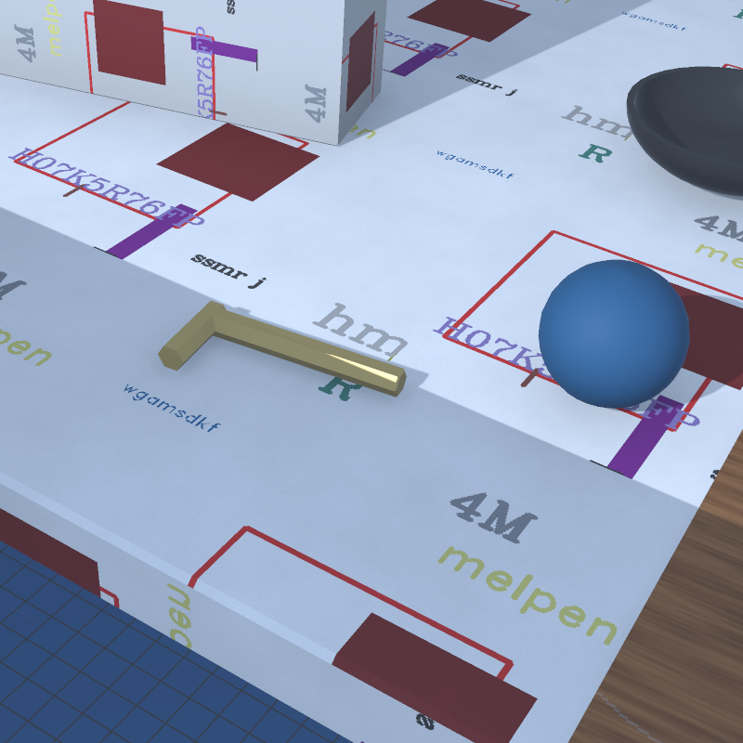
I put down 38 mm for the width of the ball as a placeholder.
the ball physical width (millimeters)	44
